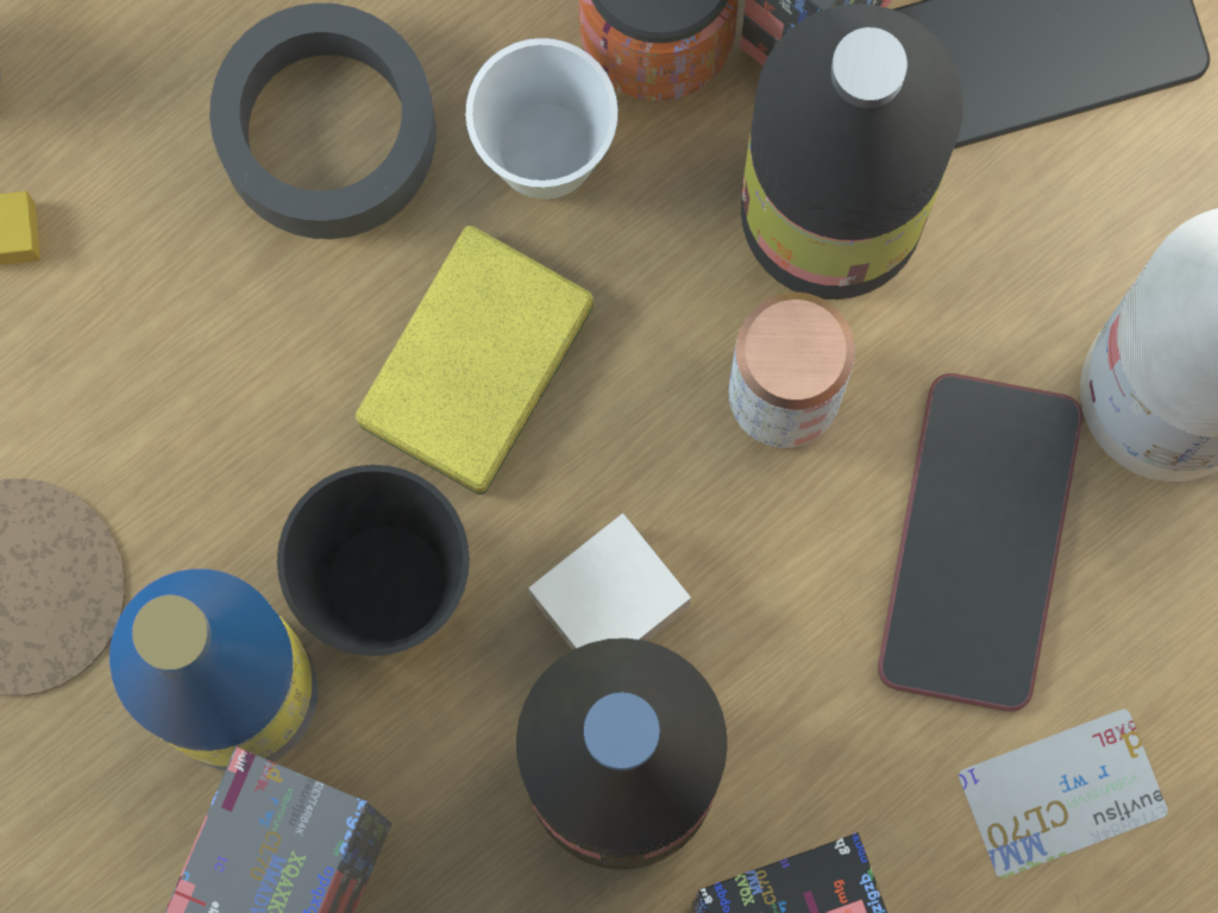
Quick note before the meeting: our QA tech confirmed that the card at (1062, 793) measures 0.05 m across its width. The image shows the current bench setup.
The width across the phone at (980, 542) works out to 0.07 m.
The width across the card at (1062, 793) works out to 0.05 m.
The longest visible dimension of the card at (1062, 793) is 0.08 m.
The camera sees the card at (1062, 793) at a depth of 1.88 m.
